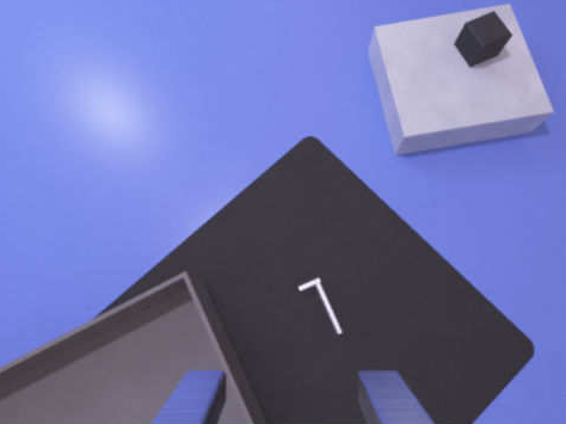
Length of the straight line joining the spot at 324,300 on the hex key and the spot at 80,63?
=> roughly 36.4 centimeters
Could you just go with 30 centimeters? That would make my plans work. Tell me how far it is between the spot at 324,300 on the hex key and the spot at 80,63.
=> roughly 36.4 centimeters
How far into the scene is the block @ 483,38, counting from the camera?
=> roughly 31.5 centimeters
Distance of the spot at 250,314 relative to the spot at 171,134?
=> roughly 19.8 centimeters
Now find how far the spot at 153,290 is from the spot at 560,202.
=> roughly 36.5 centimeters
